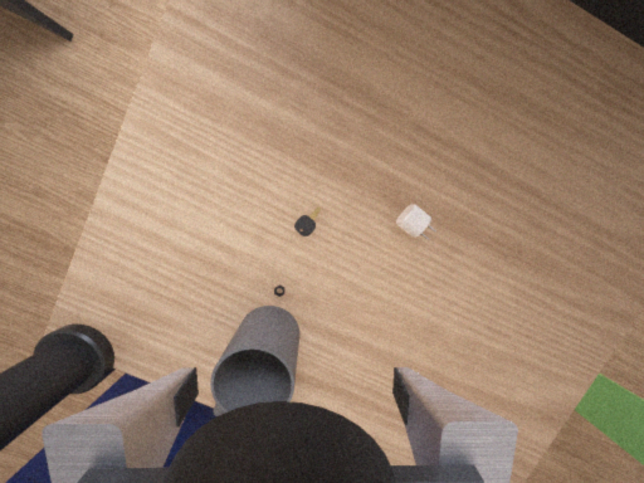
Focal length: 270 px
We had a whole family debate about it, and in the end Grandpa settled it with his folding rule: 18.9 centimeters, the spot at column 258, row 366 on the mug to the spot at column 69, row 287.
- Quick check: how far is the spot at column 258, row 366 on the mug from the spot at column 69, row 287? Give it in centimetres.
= 18.9
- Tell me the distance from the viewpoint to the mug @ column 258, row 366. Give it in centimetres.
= 25
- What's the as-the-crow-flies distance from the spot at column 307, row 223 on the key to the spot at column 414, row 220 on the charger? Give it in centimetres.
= 9.3
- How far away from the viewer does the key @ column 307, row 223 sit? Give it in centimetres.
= 24.1
